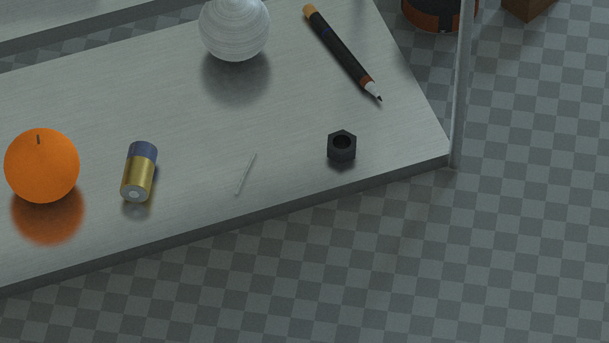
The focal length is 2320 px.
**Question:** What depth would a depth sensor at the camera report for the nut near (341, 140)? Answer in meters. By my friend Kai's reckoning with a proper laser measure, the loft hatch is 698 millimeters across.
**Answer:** Approx. 2.08 m

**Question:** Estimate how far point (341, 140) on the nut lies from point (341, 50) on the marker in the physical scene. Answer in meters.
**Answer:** Approx. 0.1 m

